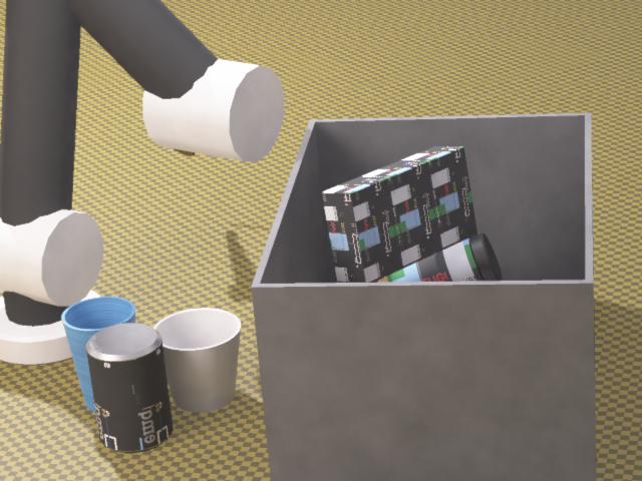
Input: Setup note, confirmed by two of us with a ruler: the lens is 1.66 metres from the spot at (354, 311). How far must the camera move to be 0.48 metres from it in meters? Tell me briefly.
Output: That would be 1.18 metres.
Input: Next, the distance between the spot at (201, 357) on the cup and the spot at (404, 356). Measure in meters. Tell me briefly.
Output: Straight line: 0.28 metres.
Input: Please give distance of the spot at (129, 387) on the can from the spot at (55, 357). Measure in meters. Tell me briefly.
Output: I get 0.23 metres.
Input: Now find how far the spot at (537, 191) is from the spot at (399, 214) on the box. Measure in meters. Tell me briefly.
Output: 0.26 metres
